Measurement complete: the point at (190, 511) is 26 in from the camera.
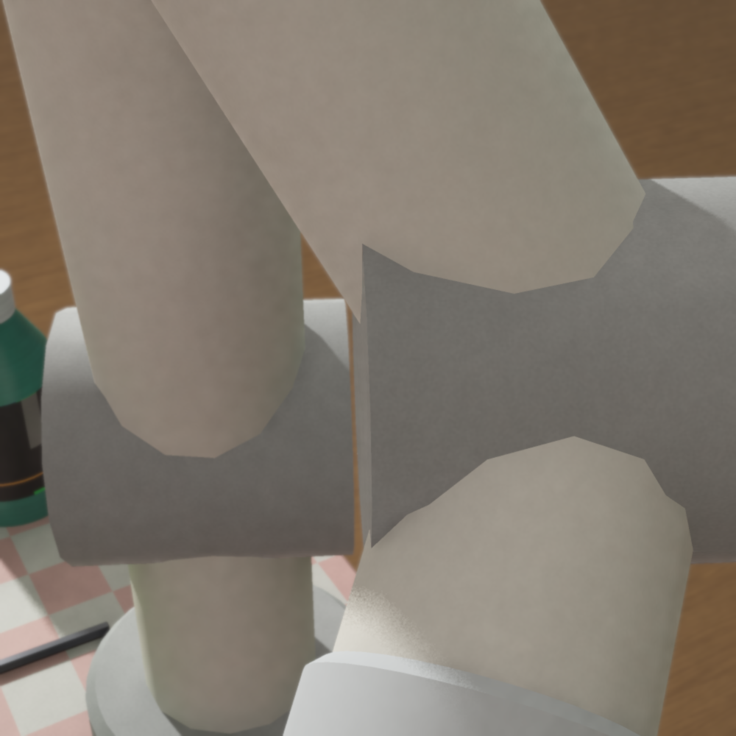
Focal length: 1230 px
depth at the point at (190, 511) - 26 in
